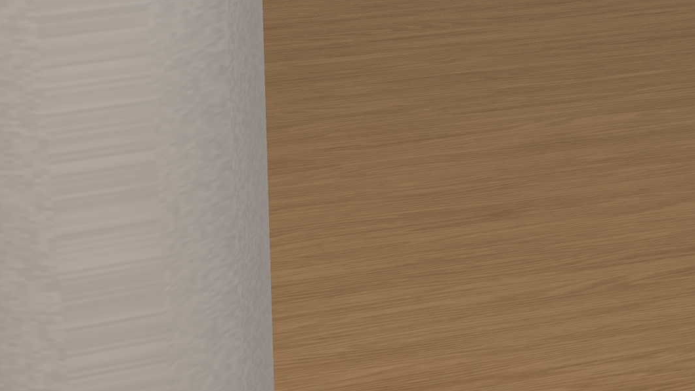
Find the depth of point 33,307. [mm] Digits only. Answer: 290
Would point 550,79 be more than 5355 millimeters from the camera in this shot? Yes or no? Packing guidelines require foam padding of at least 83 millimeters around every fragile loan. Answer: No.
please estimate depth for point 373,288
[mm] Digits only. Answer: 2874
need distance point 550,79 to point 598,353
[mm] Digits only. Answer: 1384
